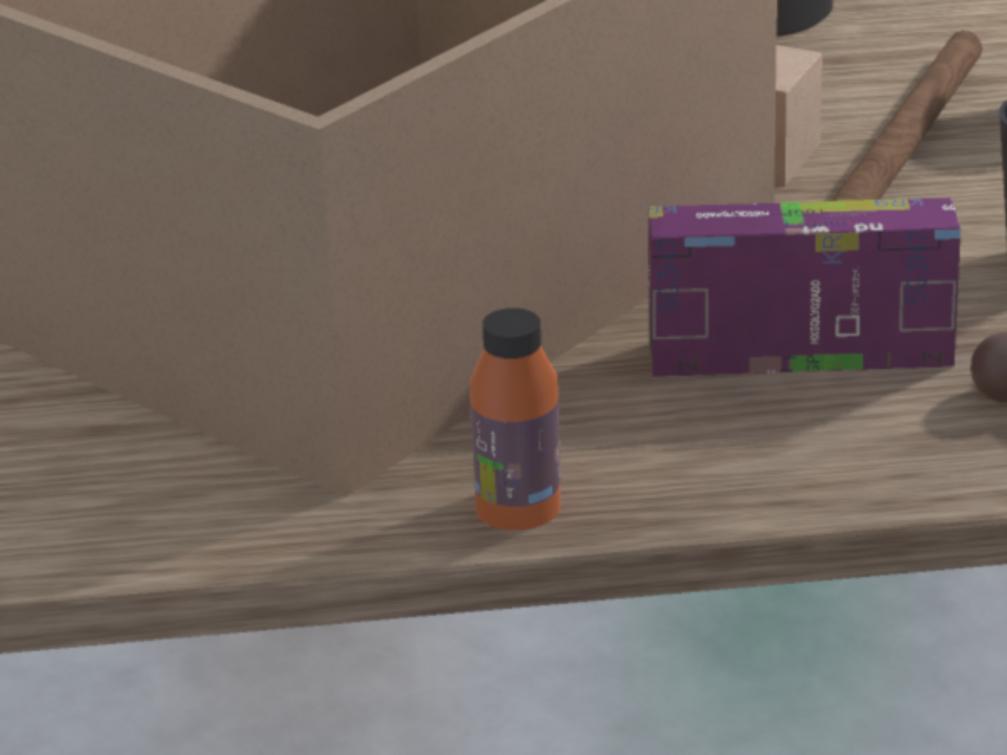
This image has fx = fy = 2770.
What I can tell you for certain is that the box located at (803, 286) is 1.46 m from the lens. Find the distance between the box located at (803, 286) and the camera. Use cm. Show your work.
Depth = 146.0 cm, as given
No estimate is needed, so the answer is 146.0 cm.
